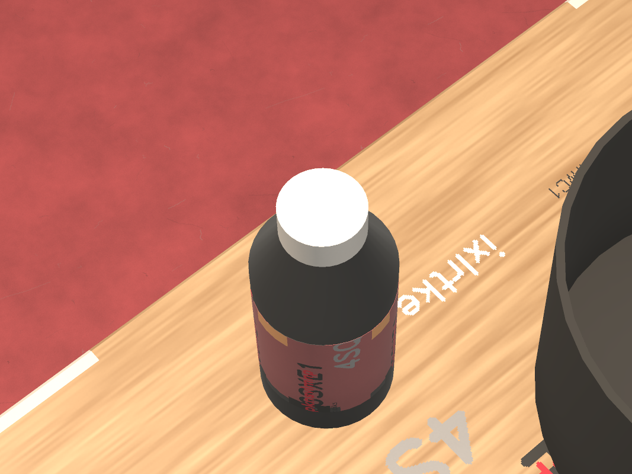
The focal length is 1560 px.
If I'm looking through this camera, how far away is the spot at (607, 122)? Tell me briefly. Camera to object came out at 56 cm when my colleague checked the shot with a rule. The camera is 56 cm from the spot at (607, 122).
